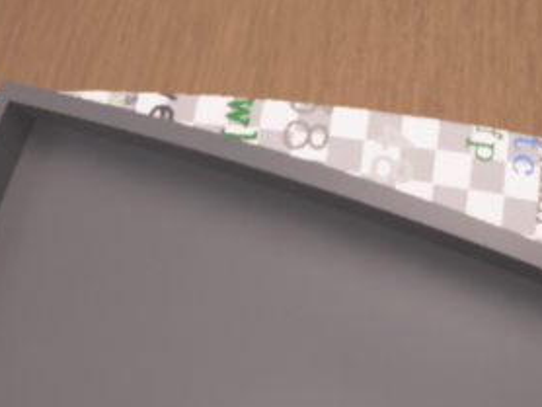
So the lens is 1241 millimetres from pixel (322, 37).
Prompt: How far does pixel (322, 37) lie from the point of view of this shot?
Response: 1241 millimetres

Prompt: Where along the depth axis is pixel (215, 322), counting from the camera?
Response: 171 millimetres

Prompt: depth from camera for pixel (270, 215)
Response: 177 millimetres

